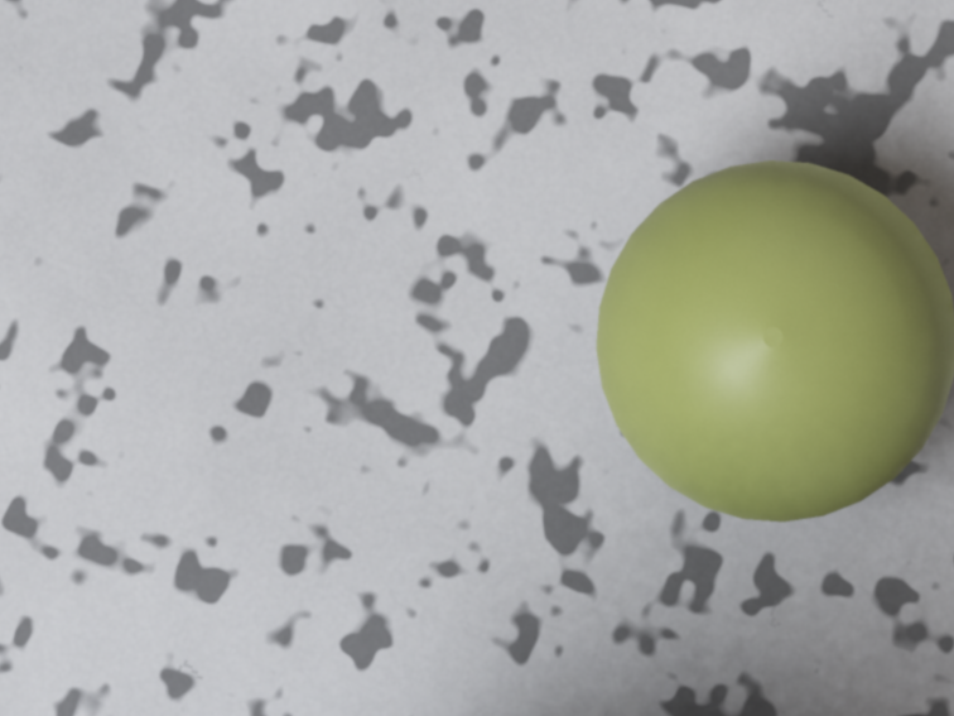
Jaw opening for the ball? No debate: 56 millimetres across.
56 millimetres.
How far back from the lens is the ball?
About 404 millimetres.
